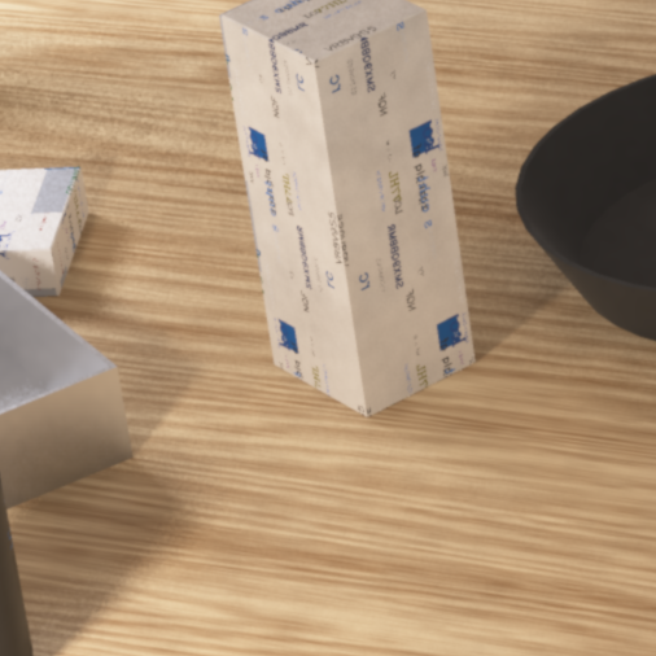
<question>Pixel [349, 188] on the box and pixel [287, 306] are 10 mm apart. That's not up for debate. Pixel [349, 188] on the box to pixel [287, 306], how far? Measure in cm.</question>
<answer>I think there's been a mix-up: it looks like 10 centimeters, not 10 mm.</answer>
